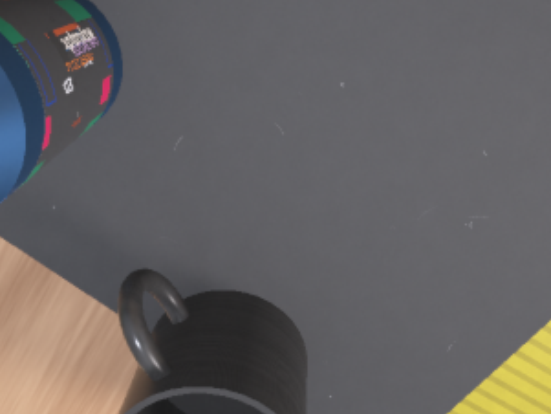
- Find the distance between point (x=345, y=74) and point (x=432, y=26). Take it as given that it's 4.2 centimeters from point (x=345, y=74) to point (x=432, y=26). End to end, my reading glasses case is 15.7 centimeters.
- 4.2 centimeters
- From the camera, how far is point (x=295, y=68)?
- 29.1 centimeters
